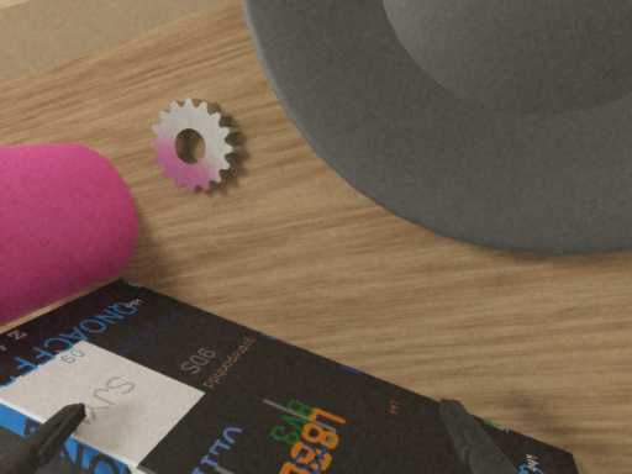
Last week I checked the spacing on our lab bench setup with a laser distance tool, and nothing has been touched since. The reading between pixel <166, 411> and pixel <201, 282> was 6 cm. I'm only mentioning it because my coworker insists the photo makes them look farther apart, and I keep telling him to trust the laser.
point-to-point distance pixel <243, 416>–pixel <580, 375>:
10 cm
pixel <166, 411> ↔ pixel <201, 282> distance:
6 cm
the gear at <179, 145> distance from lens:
16 cm
